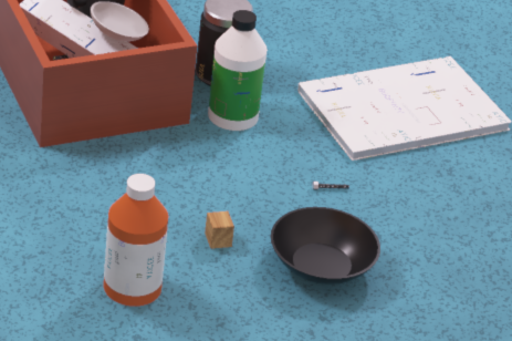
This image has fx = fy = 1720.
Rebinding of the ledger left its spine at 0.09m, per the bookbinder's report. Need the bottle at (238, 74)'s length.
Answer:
About 0.16m.
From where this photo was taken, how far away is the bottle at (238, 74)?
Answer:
About 2.14m.
